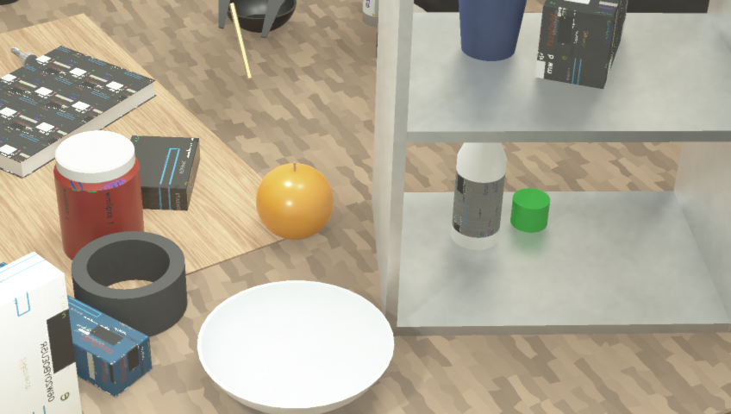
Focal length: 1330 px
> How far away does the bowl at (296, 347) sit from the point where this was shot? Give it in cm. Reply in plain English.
About 121 centimeters.
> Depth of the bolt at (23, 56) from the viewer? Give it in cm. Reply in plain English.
162 centimeters from the camera.
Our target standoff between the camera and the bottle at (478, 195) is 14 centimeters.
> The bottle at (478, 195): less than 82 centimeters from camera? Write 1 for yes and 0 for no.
0
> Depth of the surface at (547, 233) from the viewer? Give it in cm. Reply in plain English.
136 centimeters from the camera.
